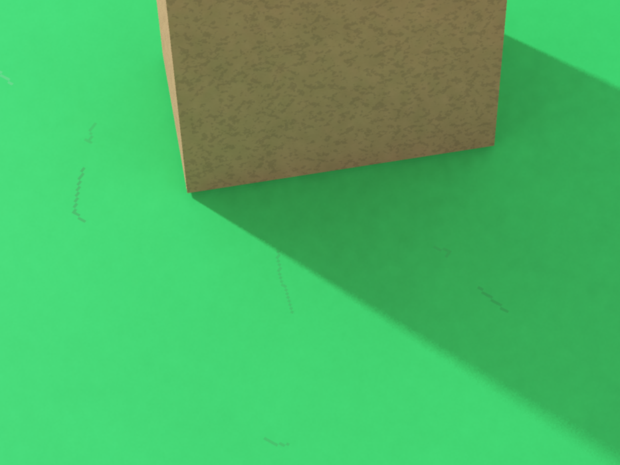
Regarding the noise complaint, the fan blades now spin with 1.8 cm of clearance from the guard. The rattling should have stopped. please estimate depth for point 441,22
51.9 cm
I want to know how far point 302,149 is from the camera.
55.2 cm
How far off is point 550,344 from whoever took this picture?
53.6 cm
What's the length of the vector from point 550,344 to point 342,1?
9.4 cm
